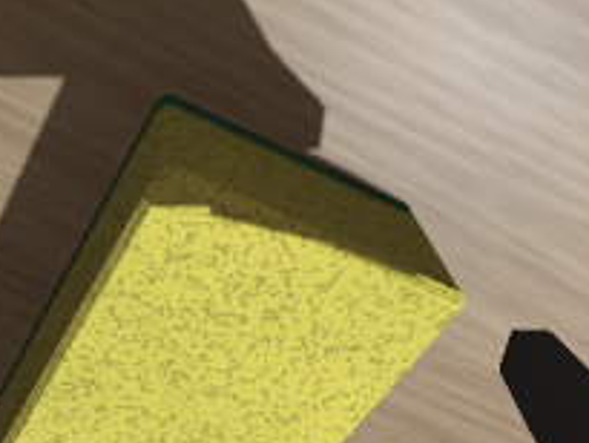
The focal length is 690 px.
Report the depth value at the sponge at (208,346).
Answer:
15.3 cm.
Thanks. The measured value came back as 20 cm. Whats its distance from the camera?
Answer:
20 cm.
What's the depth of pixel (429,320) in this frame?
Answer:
20.7 cm.
